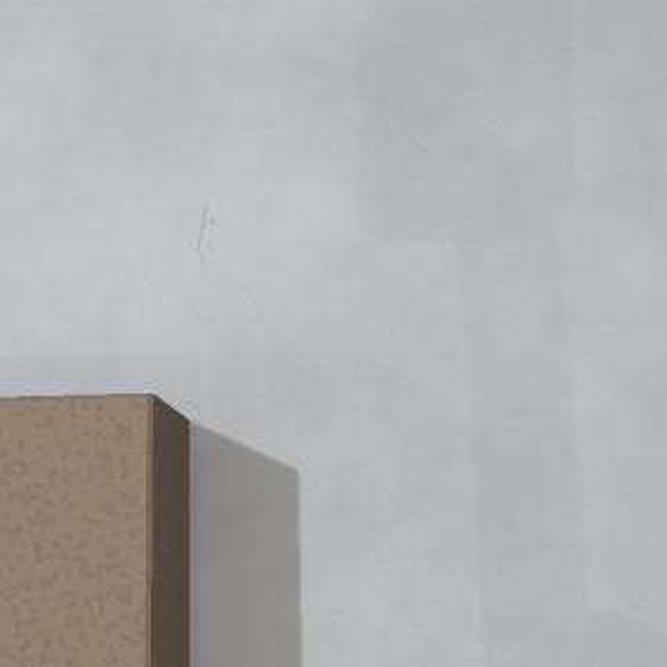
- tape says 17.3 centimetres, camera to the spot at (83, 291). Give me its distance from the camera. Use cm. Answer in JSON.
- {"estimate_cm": 17.3}
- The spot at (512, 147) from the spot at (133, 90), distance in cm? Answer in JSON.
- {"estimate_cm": 9}
